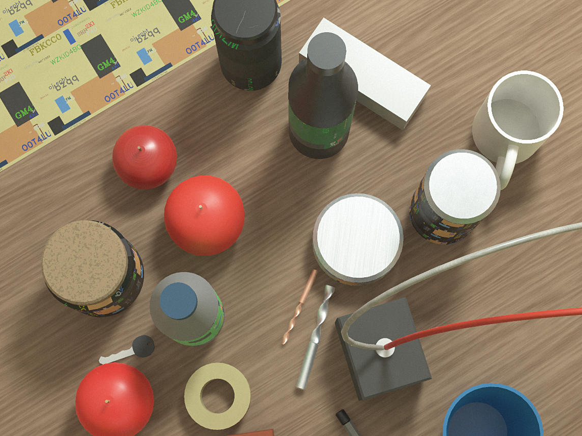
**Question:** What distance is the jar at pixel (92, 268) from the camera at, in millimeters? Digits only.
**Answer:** 903

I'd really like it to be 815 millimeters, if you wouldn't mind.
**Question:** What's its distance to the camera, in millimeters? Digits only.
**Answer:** 903

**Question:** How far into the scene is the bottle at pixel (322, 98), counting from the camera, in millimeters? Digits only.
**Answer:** 859

